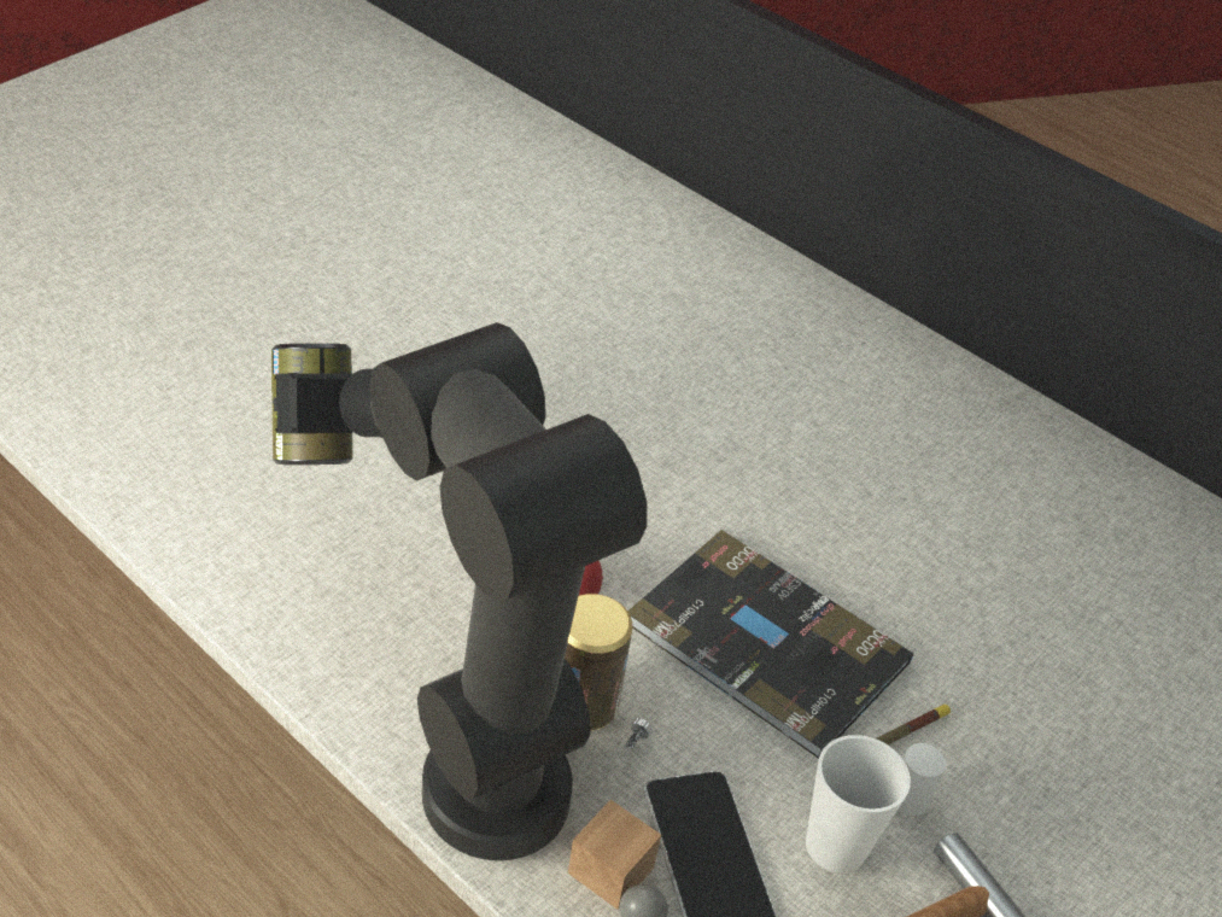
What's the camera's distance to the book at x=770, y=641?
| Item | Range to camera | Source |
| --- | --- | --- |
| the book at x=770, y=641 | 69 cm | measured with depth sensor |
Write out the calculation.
Depth ≈ 69.0 cm, as given
There's nothing to calculate: the depth is 69.0 cm.
